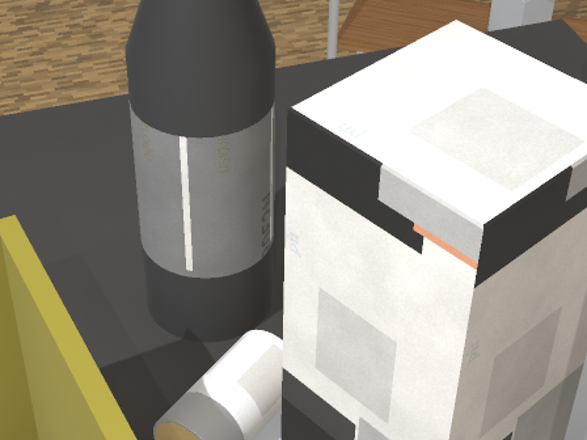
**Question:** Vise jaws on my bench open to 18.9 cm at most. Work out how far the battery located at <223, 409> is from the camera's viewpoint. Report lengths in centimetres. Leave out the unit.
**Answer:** 46.4

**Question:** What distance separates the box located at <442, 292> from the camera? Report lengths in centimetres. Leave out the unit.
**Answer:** 32.3

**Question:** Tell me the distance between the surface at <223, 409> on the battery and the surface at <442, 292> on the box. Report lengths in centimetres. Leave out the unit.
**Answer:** 16.6

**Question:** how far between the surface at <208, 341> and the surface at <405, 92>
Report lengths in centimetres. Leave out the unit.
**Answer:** 22.5

